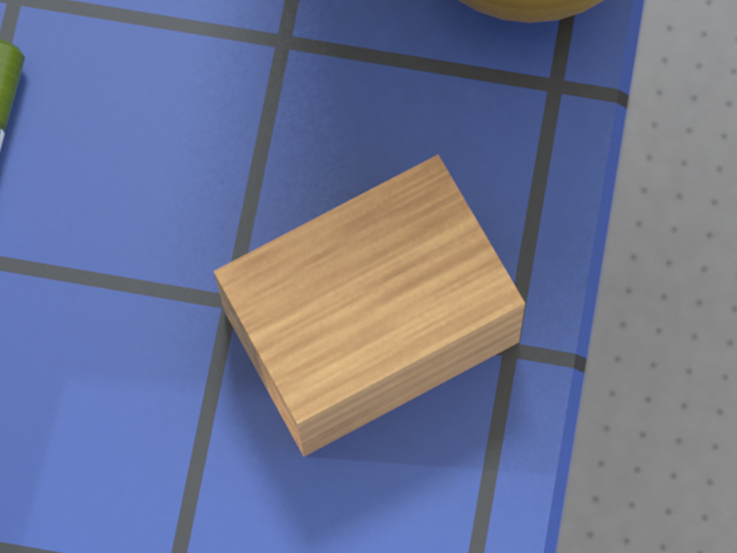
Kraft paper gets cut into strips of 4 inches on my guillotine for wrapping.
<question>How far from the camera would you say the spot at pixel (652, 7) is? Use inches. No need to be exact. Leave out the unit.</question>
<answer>55</answer>
